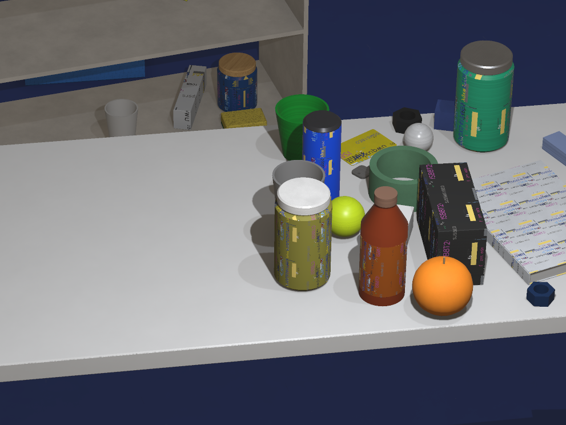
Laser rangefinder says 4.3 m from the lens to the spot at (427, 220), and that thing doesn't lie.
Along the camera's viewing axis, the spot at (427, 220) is 4.3 m out.
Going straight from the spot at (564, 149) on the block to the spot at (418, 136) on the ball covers 0.3 m.
